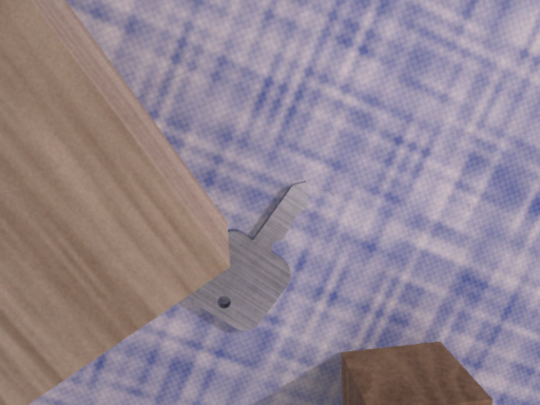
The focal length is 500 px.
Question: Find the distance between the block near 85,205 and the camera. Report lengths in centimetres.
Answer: I'd say 10.4 centimeters.

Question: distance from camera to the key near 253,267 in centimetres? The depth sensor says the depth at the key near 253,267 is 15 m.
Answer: Roughly 15 centimeters. The 15 m figure must have the wrong number or unit.

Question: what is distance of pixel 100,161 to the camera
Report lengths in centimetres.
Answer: Maybe 10.2 centimeters.

